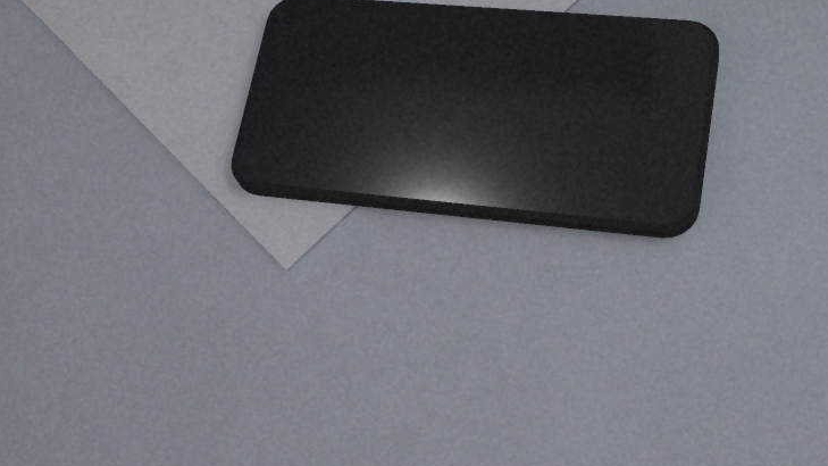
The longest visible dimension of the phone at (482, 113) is 15.5 centimetres.
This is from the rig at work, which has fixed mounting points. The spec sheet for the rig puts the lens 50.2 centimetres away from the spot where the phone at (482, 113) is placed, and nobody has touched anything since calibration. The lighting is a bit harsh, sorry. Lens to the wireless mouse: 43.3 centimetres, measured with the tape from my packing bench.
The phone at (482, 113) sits 50.2 centimetres from the camera.
